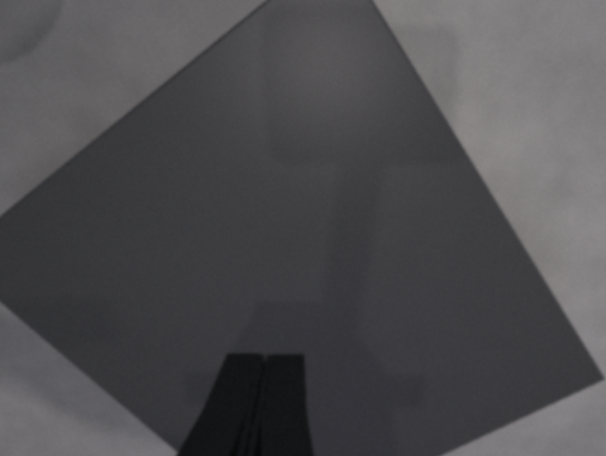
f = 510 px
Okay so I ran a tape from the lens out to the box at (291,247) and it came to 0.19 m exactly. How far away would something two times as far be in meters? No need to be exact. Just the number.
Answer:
0.38
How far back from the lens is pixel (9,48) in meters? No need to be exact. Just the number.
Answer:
0.21
